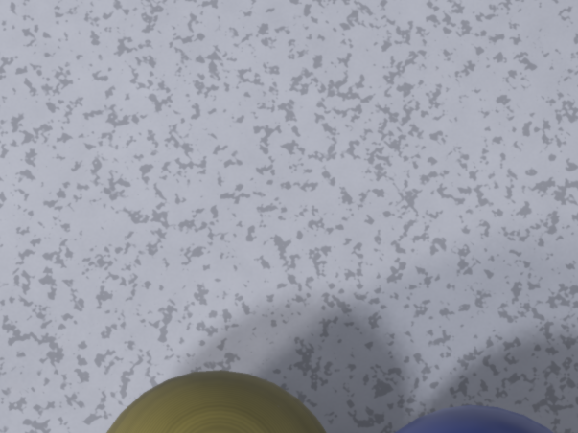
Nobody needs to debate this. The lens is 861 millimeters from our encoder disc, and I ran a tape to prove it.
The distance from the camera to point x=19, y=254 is 827 millimeters.
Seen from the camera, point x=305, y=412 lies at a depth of 759 millimeters.
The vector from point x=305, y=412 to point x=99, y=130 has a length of 125 millimeters.
